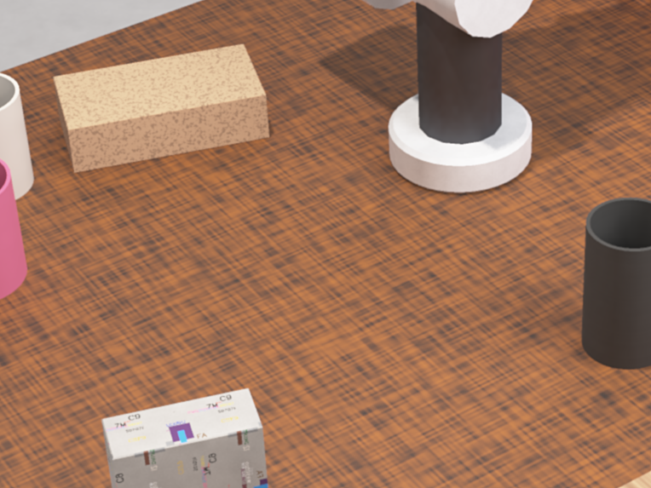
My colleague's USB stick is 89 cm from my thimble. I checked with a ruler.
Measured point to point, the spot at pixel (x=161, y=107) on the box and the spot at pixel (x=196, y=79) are 5 cm apart.
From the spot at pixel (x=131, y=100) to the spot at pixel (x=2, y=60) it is 152 cm.
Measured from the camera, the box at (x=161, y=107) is 173 cm away.
